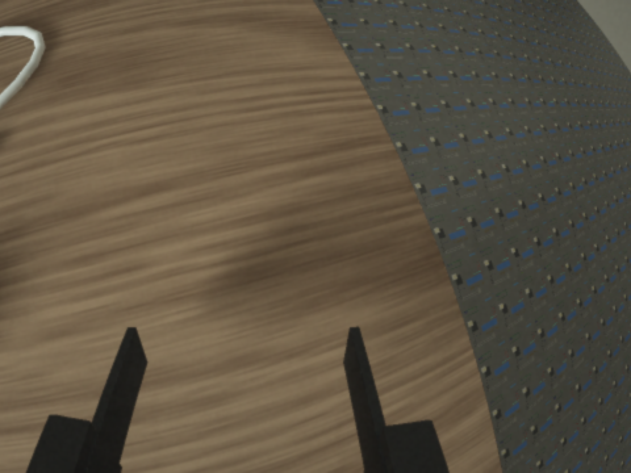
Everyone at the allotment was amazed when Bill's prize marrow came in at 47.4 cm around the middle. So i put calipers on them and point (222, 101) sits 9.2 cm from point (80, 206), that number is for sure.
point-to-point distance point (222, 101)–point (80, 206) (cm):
9.2
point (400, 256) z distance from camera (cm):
18.2
